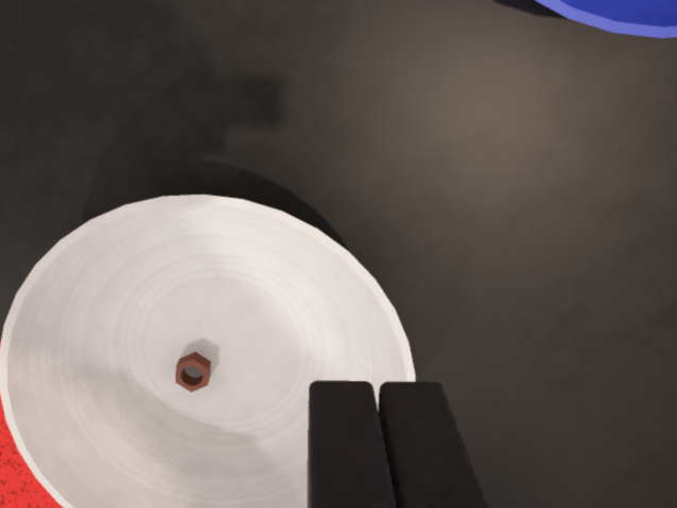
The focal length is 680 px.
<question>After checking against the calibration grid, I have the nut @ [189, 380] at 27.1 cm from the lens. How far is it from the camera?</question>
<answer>27.1 cm</answer>
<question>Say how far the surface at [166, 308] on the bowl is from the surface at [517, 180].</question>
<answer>~14.2 cm</answer>
